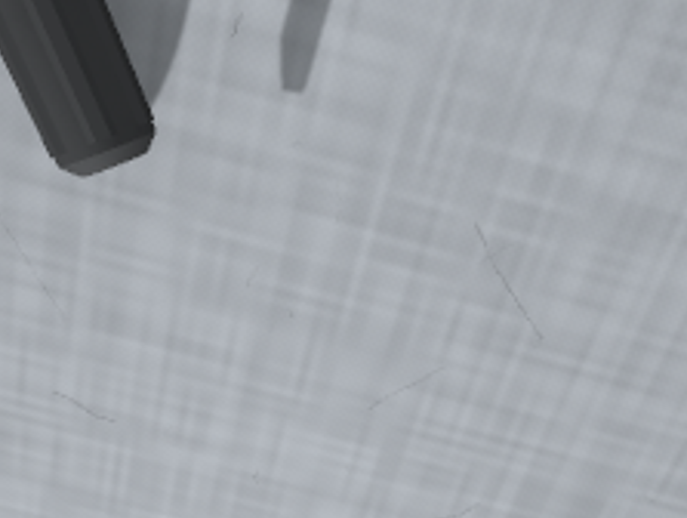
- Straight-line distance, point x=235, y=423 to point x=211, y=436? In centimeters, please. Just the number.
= 0.7
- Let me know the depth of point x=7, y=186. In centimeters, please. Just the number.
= 15.8
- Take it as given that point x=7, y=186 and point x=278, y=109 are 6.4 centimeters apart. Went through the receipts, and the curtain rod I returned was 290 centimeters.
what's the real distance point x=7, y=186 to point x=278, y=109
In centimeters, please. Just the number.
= 6.4
